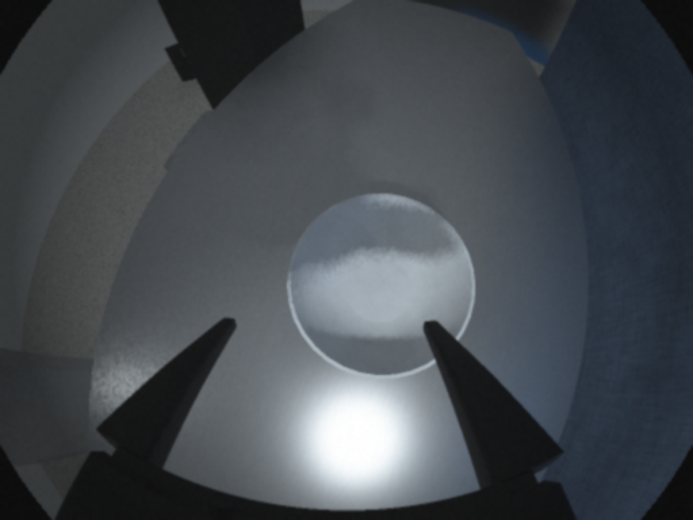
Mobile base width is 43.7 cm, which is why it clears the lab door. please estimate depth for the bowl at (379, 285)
23.4 cm
